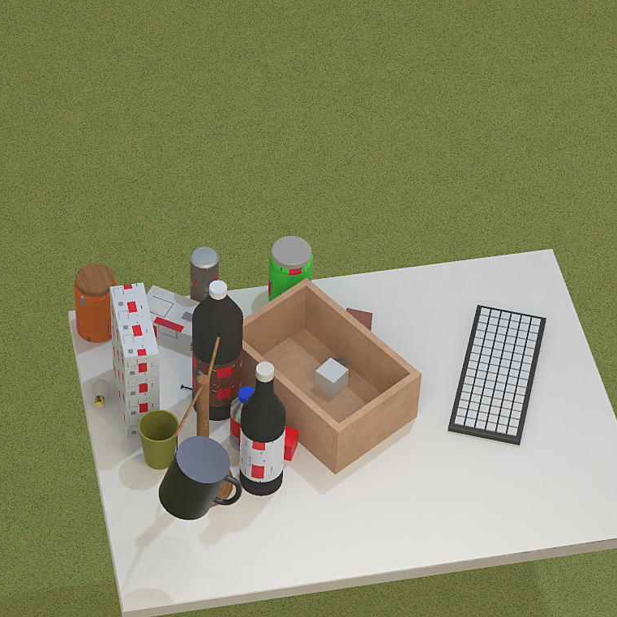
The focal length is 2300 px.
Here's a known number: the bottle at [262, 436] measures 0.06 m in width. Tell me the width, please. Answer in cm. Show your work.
True size ≈ 6.0 cm, as given
There's nothing to calculate: the width is 6.0 cm.
